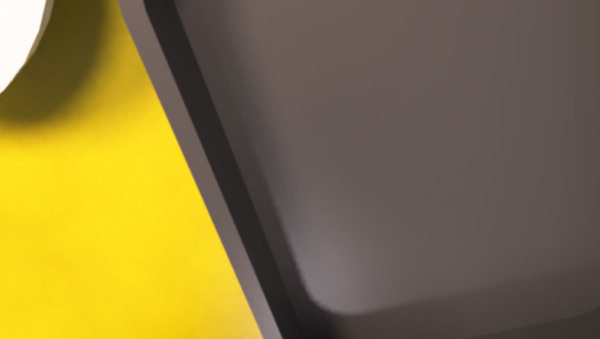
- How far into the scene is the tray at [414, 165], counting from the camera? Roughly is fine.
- 7 inches
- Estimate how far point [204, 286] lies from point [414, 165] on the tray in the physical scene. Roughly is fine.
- 4 inches
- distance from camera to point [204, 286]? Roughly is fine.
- 9 inches
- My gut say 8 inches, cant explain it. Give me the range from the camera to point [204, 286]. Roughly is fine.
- 9 inches
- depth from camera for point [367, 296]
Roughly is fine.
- 8 inches
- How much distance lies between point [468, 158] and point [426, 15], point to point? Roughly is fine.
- 2 inches
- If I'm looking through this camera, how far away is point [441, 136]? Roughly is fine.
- 7 inches
